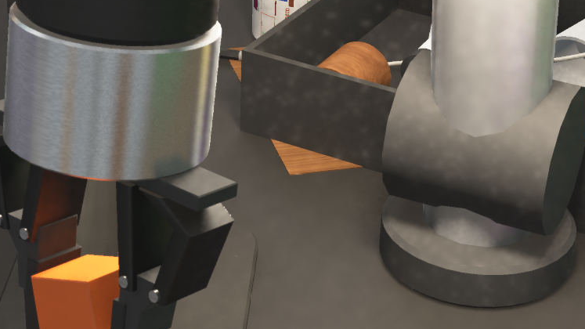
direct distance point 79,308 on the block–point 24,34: 11.1 centimeters
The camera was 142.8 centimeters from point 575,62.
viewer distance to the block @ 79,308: 60.6 centimeters
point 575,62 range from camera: 142.8 centimeters
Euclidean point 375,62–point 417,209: 21.3 centimeters
